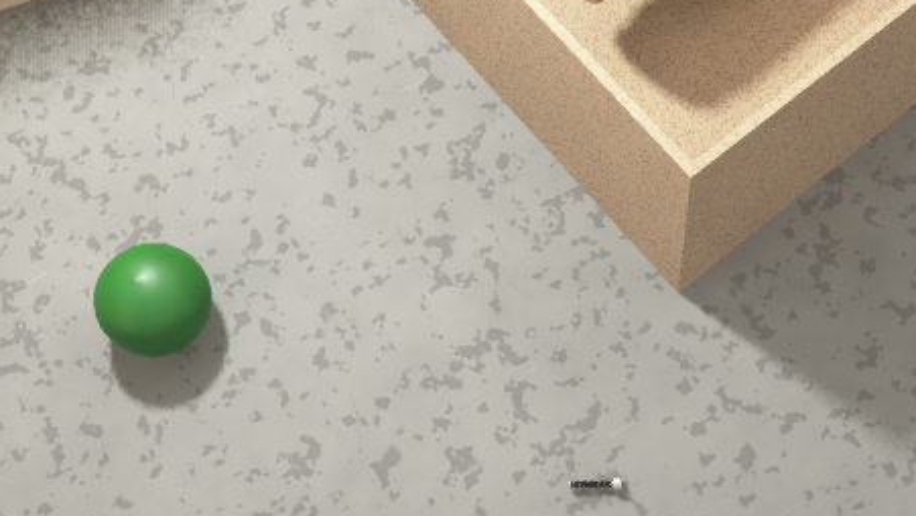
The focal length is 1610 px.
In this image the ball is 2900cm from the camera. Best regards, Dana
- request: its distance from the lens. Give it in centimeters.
It looks closer to 90.8cm, so I'd double-check that 2900cm.
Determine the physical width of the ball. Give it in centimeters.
6.4cm
